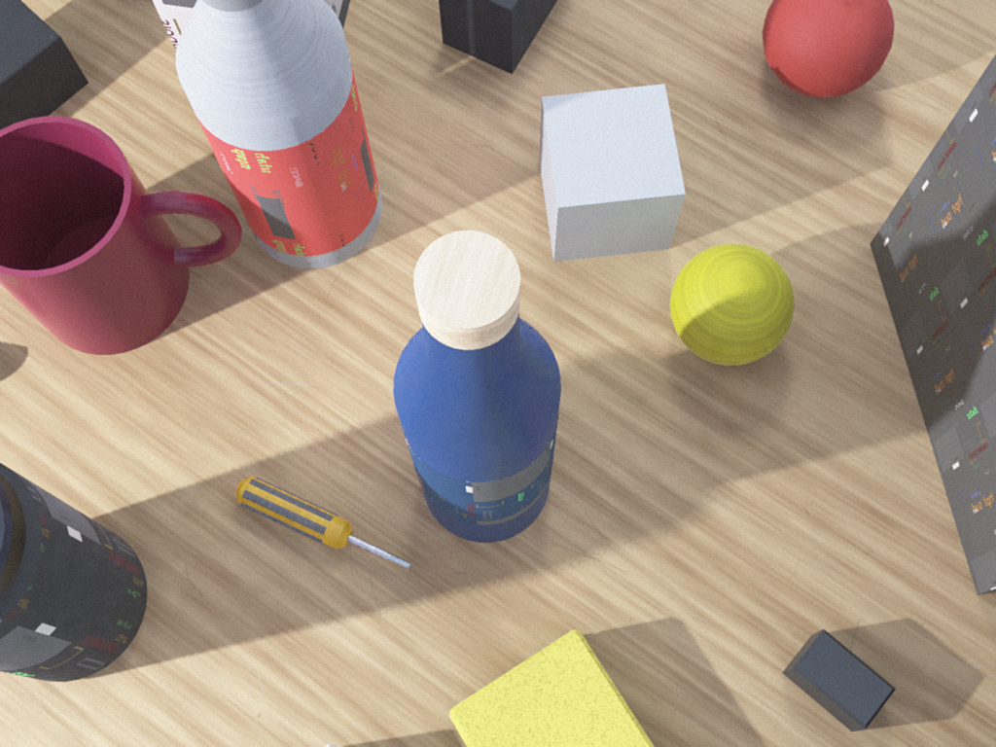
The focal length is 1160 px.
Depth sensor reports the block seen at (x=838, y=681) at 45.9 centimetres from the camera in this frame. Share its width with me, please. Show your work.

Depth ~ 45.9 cm, as given
Edges: (820, 704), (858, 657)
Apparent size = sqrt((858 - 820)**2 + (704 - 657)**2) = 60 px
Physical size = depth * apparent size / focal length = 45.9 * 60 / 1160 = 2.4 cm
